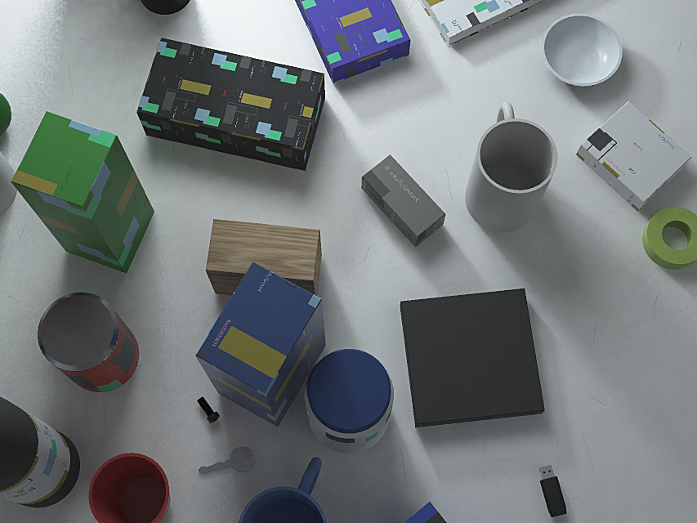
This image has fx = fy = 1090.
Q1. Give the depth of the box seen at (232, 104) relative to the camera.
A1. 1113 millimeters or so.

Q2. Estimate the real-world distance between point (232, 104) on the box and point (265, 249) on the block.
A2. I get 170 millimeters.

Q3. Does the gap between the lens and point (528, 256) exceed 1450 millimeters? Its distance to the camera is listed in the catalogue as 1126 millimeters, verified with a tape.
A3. nope

